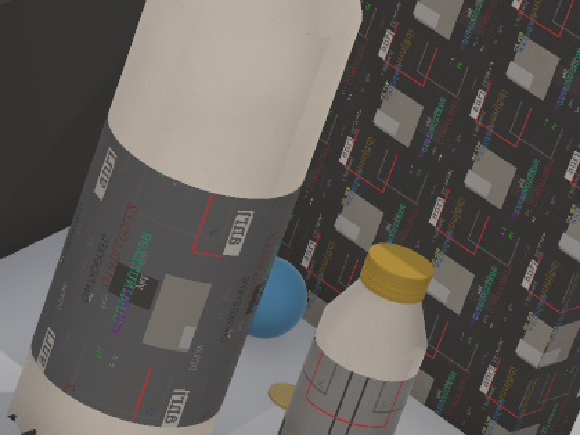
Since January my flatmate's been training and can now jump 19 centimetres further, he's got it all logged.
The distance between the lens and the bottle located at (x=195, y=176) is 160 centimetres.
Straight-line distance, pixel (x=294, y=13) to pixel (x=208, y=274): 12 centimetres.
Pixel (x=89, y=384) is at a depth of 164 centimetres.
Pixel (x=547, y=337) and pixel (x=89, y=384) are 25 centimetres apart.
